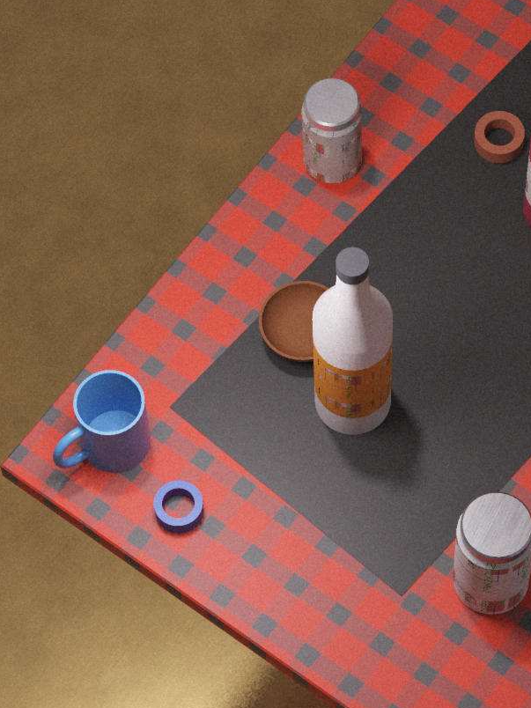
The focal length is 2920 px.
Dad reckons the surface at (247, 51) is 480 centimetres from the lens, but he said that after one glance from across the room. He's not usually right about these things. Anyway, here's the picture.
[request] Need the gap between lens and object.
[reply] 415 centimetres.
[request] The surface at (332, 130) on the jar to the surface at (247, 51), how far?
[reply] 125 centimetres.
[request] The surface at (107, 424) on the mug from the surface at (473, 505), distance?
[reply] 41 centimetres.
